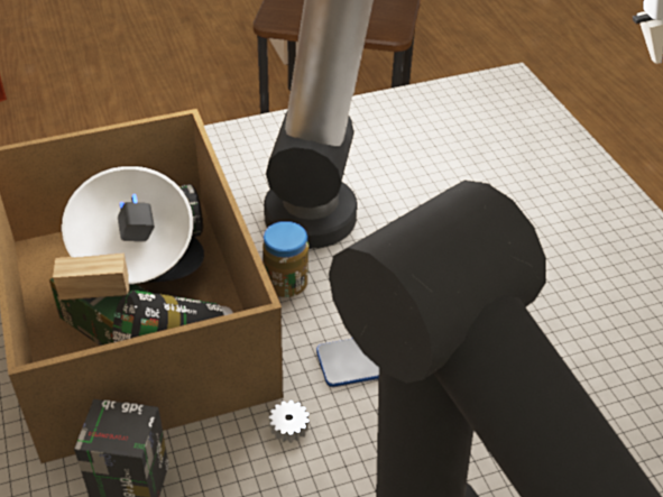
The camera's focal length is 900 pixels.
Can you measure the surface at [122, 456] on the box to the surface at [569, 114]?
39.5 in.
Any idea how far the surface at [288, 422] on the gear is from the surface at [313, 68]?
17.3 in.
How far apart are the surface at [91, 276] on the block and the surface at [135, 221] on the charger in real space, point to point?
4.3 in.
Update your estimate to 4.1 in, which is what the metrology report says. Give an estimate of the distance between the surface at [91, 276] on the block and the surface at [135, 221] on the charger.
4.1 in.
